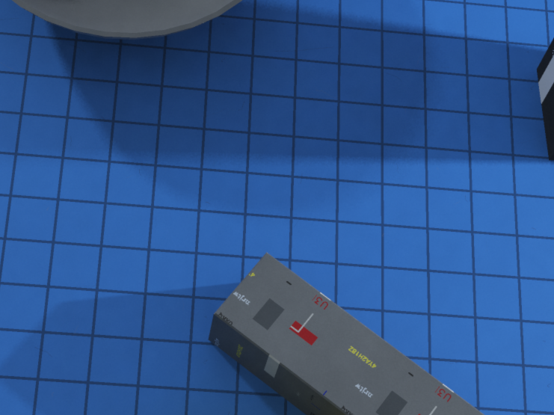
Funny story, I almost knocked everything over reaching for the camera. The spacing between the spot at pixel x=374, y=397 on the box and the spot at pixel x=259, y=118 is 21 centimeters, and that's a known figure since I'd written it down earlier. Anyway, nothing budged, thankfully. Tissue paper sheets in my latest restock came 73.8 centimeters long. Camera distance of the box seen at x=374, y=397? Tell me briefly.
That's 78.1 centimeters.
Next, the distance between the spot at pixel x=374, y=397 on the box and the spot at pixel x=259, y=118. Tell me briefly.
You said it's 21 centimeters.
